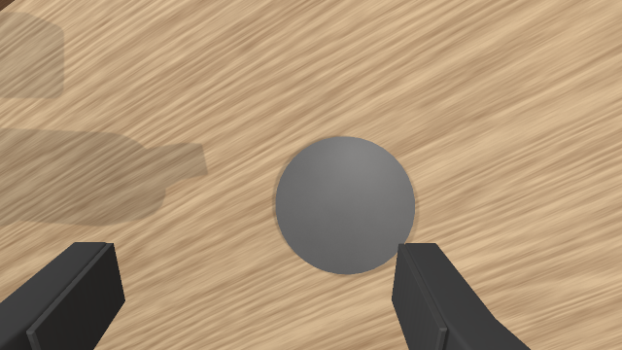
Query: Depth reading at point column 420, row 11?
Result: 22.6 centimetres
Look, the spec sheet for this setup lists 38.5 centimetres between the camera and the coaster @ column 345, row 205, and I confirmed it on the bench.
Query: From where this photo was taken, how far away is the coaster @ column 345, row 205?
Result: 38.5 centimetres
